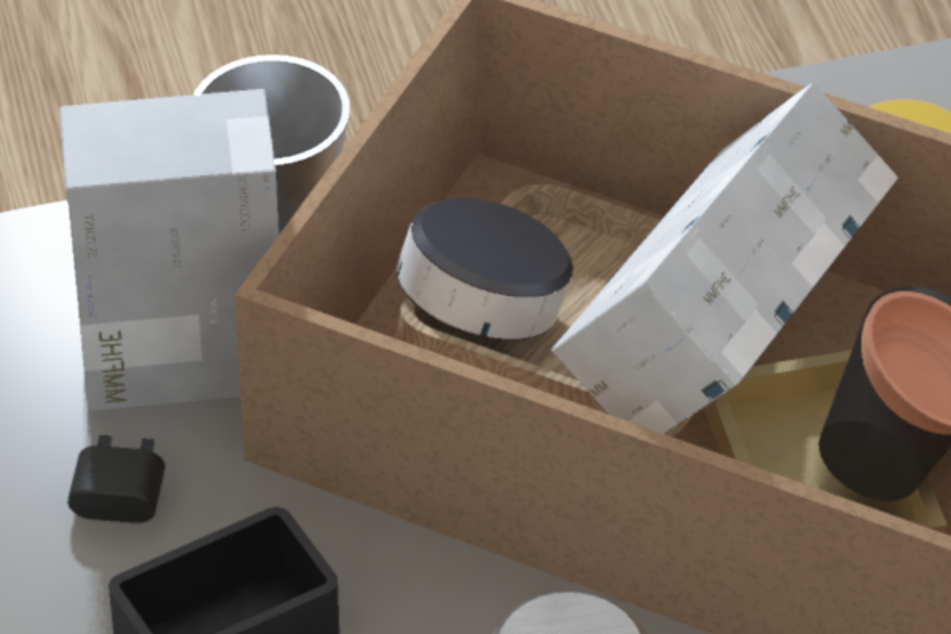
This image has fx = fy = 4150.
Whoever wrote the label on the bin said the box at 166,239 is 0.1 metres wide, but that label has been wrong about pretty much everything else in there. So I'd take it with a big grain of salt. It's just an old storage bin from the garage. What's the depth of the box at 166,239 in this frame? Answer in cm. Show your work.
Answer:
Actual size: about 9.9 cm
Endpoints: (73, 258), (273, 240)
Size in pixels = sqrt((273 - 73)^2 + (258 - 240)^2) = 201 px
Depth = focal length * actual size / size in pixels = 4150 * 9.9 / 201 = 204.4 cm
